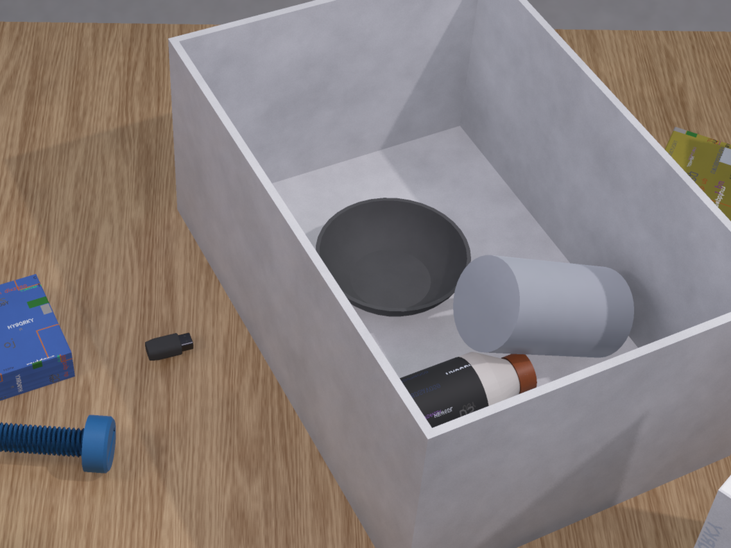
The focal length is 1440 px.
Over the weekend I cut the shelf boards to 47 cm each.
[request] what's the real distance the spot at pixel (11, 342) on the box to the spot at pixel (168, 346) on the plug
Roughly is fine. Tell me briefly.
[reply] ~11 cm
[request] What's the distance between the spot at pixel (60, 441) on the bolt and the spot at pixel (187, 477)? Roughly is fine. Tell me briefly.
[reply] Estimated: 9 cm.
